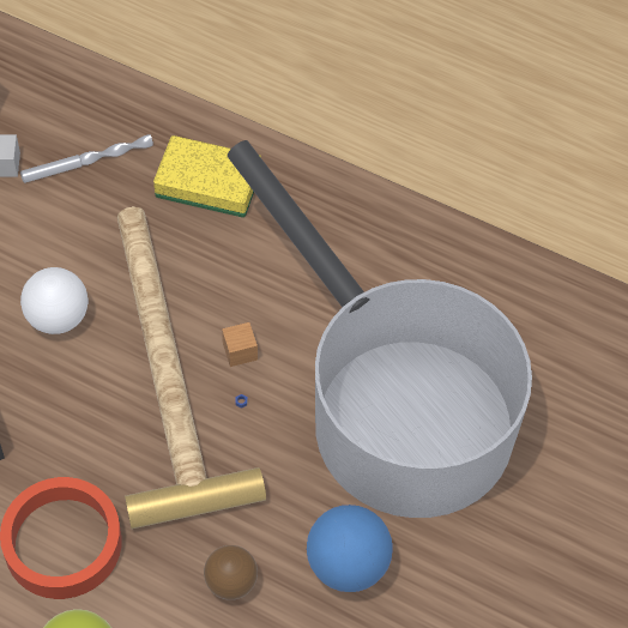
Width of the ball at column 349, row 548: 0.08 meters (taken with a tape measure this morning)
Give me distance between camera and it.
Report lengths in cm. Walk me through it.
Actual size = 8.0 cm (your figure)
Edges: (307, 548), (392, 548)
Apparent size = 392 - 307 = 85 px
Focal length ~ 1660 px
Distance from the camera = focal length * actual size / apparent size = 1660 * 8.0 / 85 = 156.2 cm
